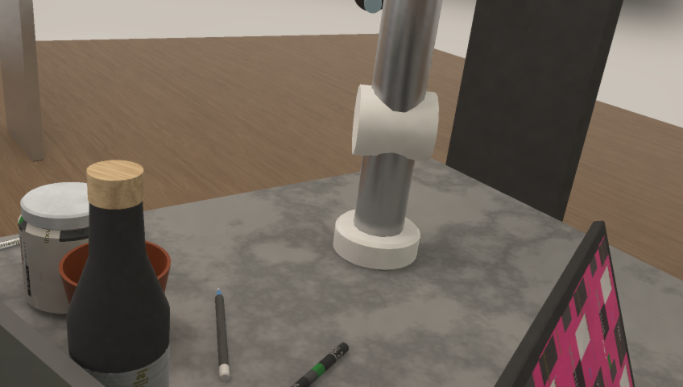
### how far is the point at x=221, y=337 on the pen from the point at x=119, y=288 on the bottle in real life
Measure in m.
Somewhere around 0.239 m.

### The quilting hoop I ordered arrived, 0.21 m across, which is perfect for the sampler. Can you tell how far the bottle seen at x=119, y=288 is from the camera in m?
About 0.371 m from the camera.

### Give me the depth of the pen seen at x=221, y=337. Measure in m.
Close to 0.596 m.

